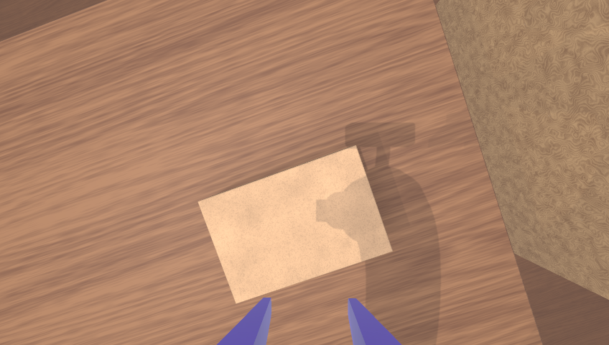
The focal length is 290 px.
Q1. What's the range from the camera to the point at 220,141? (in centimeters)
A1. roughly 38.7 centimetres

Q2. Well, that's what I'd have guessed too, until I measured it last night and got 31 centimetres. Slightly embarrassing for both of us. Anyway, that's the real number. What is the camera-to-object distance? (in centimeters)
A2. 31 centimetres

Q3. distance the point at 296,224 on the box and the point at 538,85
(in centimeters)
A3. roughly 46.6 centimetres

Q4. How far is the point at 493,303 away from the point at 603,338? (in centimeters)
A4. roughly 122 centimetres

